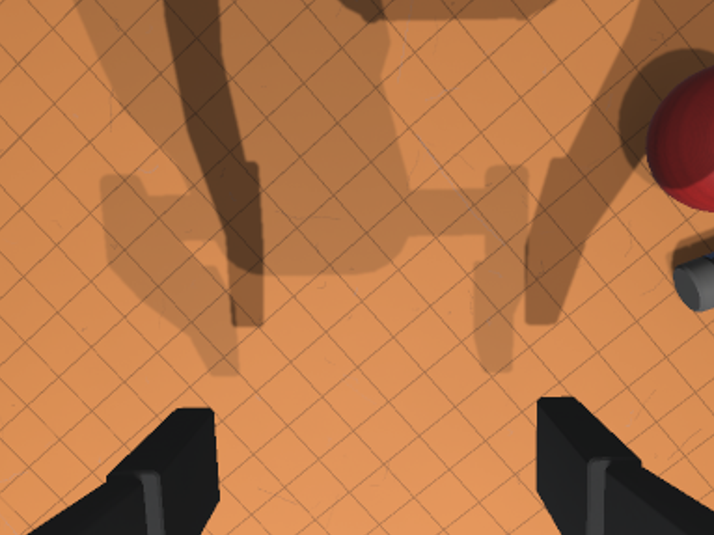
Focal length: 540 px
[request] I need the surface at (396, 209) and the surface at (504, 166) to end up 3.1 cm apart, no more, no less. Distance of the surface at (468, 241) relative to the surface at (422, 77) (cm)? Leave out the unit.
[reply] 5.6
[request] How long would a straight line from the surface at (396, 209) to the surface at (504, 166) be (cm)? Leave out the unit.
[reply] 3.9
